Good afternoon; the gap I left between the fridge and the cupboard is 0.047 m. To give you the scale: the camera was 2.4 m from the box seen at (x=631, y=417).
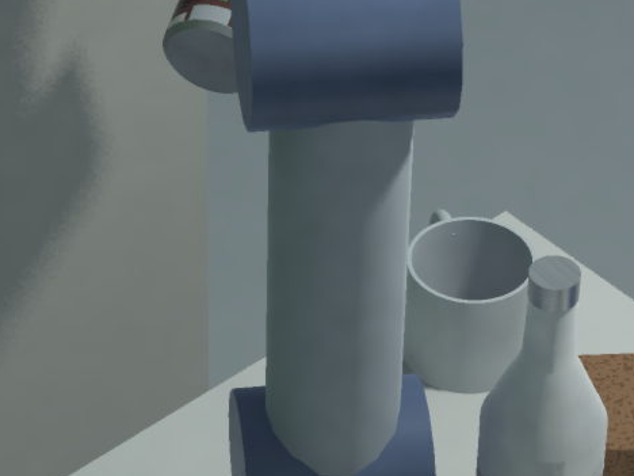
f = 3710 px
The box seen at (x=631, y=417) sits 2.4 m from the camera.
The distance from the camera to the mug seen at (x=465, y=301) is 2.41 m.
